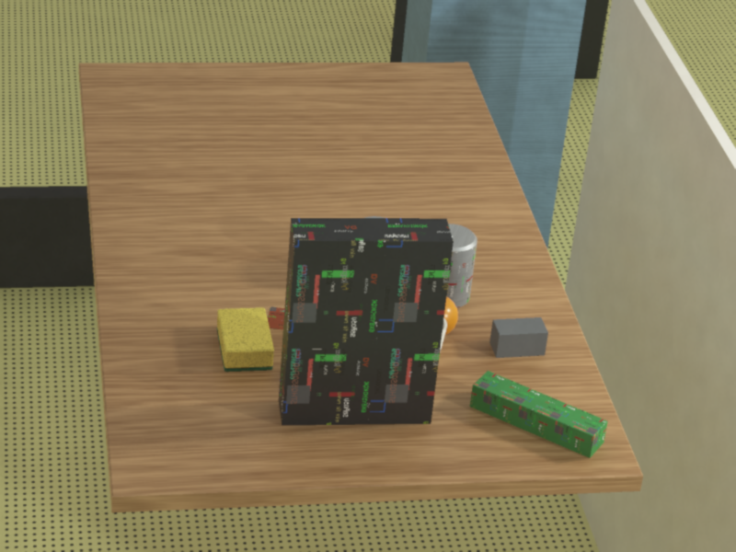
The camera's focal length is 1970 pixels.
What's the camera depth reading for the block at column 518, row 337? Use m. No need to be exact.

2.8

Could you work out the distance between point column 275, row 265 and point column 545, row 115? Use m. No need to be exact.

1.2

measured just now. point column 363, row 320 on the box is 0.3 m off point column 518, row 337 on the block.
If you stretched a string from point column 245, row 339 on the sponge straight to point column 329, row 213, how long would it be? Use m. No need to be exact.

0.4

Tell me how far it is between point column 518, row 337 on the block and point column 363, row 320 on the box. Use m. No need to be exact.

0.3

